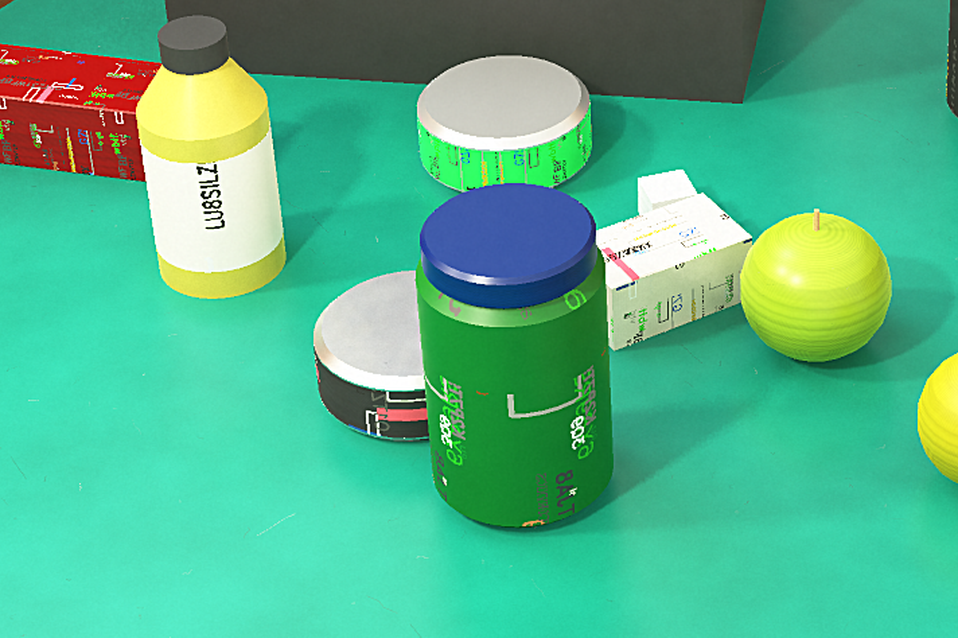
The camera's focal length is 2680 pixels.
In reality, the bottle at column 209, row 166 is 0.057 m wide.
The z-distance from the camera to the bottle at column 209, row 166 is 1.197 m.
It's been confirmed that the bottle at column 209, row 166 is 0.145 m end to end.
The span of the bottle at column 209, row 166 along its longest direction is 0.145 m.
